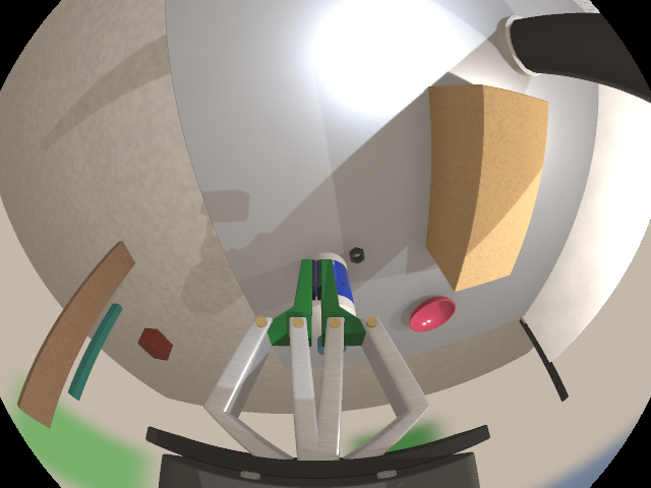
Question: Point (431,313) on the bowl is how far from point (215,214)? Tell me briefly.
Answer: It comes to 42.3 cm.

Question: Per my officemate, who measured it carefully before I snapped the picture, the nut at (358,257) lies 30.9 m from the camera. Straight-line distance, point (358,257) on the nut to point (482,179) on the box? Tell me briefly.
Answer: About 19.4 cm apart.

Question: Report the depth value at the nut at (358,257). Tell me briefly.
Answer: That 30.9 m doesn't fit this picture. I'd estimate 30.9 cm.

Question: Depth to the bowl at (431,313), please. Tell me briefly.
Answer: It's roughly 40.2 cm from the lens.

